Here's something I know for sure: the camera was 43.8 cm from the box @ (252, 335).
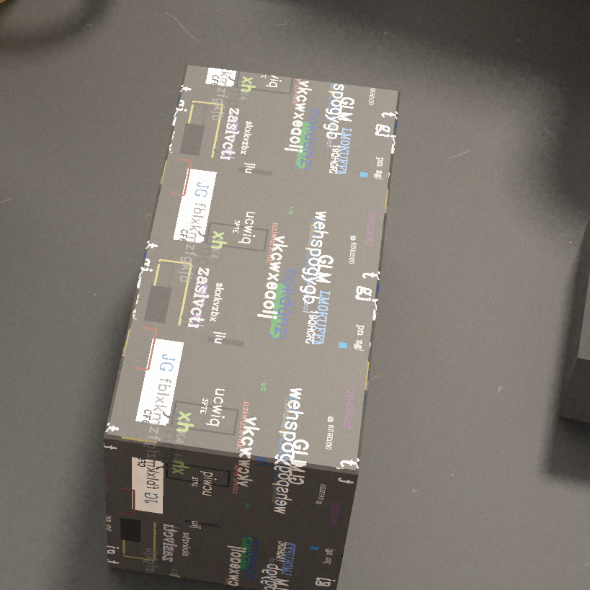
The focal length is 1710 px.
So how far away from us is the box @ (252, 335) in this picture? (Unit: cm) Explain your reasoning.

Depth ~ 43.8 cm (your figure)
No estimate is needed, so the answer is 43.8 cm.
